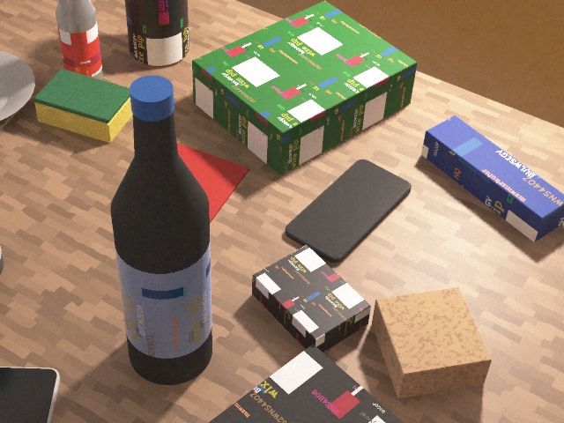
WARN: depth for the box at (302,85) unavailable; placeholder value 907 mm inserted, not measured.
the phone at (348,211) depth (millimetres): 999
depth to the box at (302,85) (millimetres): 1058
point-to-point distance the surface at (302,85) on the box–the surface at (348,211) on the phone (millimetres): 158
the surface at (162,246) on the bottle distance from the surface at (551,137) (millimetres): 566
